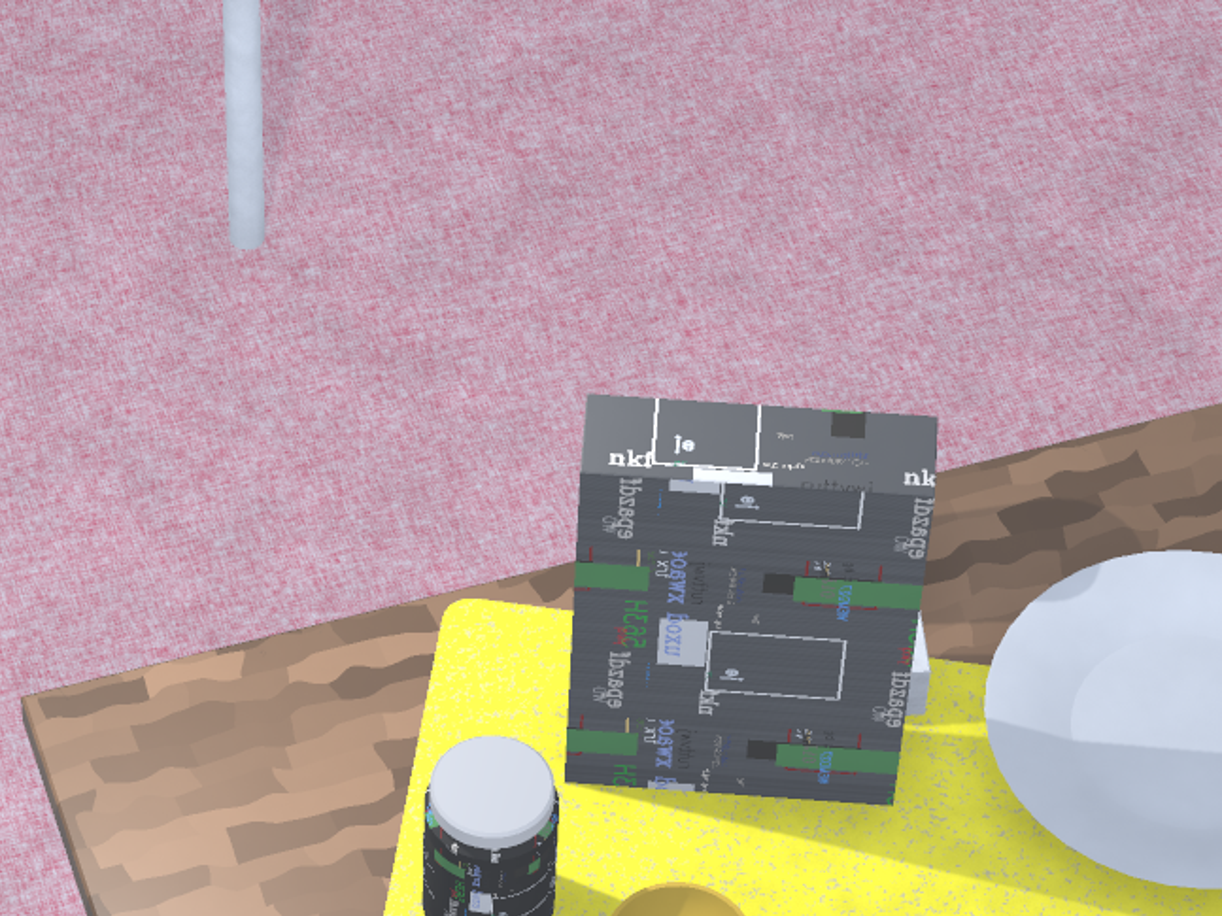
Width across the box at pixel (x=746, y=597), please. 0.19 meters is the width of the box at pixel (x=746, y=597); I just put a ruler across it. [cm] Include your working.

True span = 19.0 cm (given)
There's nothing to calculate: the width is 19.0 cm.
